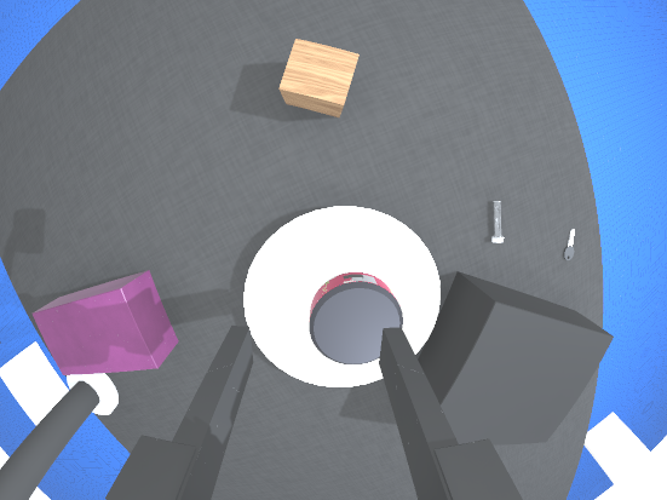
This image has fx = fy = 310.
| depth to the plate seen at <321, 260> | 29 cm. |
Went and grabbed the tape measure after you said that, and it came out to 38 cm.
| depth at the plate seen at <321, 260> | 38 cm. |
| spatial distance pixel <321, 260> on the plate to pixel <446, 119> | 24 cm. |
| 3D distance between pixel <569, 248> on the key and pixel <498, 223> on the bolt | 17 cm. |
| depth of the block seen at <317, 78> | 27 cm. |
